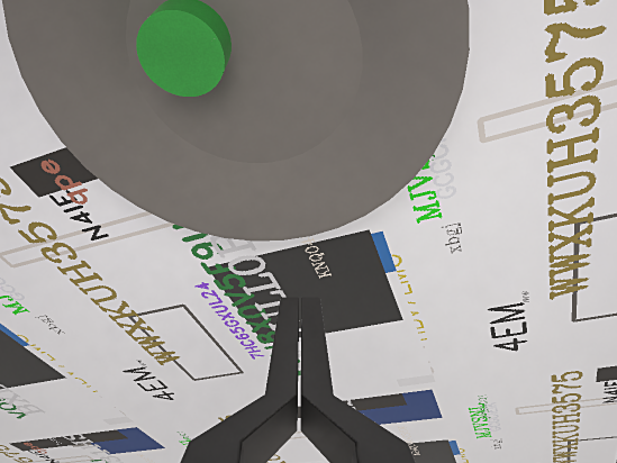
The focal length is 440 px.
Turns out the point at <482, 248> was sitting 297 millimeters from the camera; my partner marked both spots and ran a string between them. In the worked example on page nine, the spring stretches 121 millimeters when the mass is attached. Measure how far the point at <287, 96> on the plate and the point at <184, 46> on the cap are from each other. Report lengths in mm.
It comes to 55 millimeters.
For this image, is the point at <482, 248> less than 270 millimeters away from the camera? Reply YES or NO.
NO
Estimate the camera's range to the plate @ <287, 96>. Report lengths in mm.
It's 222 millimeters away.
